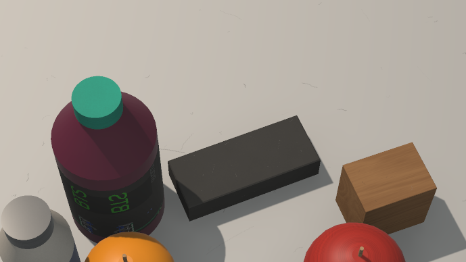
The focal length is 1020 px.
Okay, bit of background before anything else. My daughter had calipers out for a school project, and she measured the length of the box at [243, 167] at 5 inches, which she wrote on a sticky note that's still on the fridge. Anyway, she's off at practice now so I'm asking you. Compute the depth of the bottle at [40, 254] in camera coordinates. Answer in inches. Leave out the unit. 30
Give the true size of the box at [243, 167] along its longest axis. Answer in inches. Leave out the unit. 5
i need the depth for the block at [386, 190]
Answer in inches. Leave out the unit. 33
